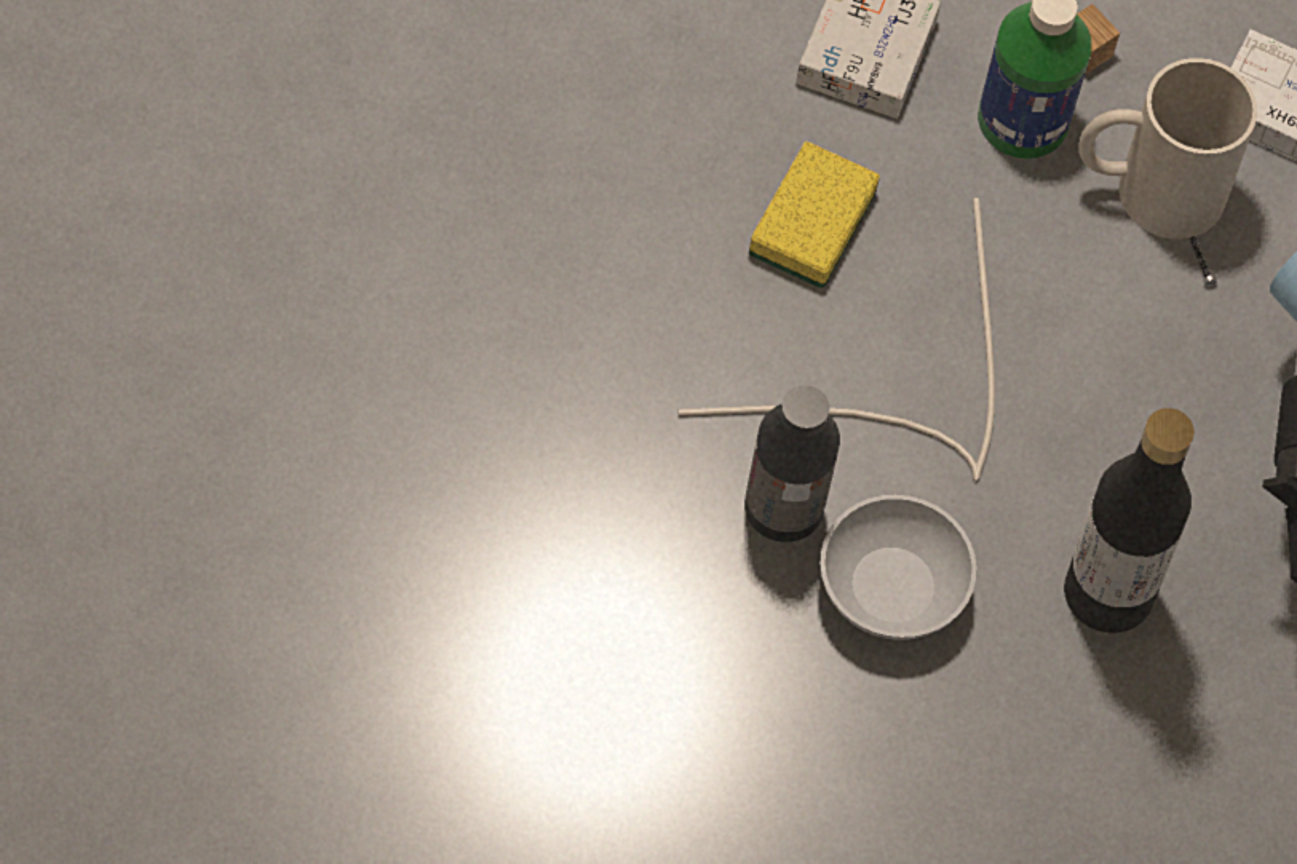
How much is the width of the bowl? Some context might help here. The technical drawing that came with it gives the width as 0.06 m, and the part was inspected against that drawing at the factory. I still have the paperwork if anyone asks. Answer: 0.06 m
